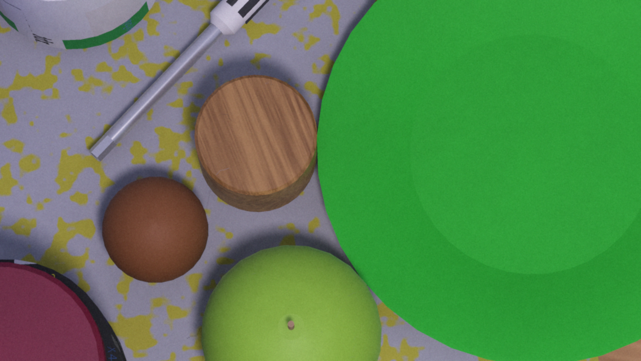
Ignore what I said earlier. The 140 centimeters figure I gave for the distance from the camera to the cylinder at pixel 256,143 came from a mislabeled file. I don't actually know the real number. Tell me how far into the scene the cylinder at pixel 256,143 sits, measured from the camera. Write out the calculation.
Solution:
True size ≈ 4.8 cm
Endpoints: (195, 143), (316, 143)
Size in the image = 316 - 195 = 121 px
Focal length ≈ 2630 px
Depth = focal length · true size / size in the image = 2630 · 4.8 / 121 = 104.3 cm
